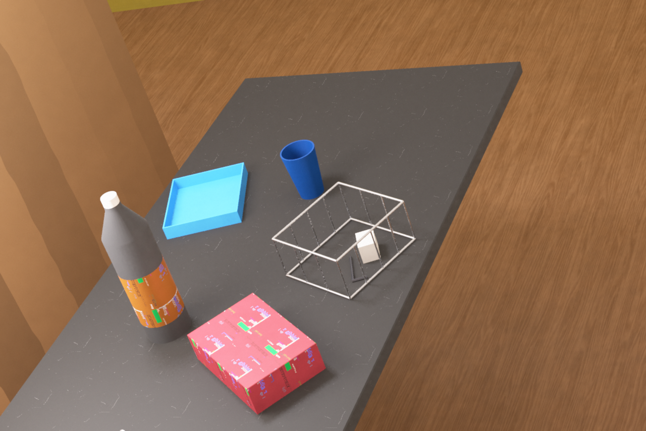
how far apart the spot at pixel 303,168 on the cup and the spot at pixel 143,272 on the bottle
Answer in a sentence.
Measured point to point, the spot at pixel 303,168 on the cup and the spot at pixel 143,272 on the bottle are 0.45 metres apart.
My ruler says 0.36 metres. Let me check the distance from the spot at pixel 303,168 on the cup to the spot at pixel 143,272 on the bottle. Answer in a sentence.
As the crow flies, the spot at pixel 303,168 on the cup to the spot at pixel 143,272 on the bottle is 0.36 metres.
